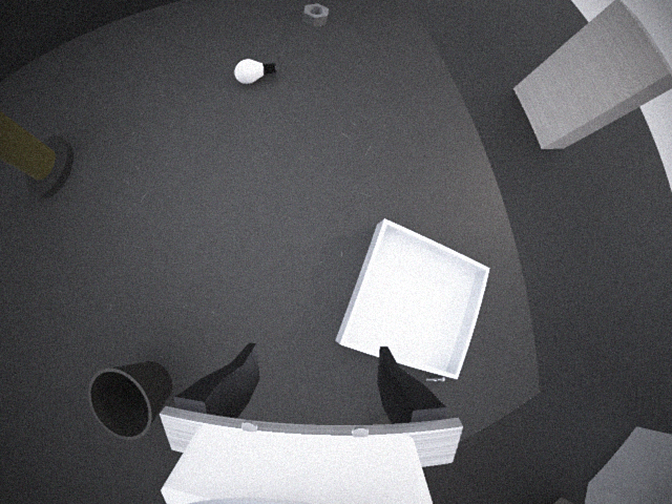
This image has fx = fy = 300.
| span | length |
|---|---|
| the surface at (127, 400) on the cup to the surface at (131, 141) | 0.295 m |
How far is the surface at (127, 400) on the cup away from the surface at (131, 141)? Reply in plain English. I get 0.295 m.
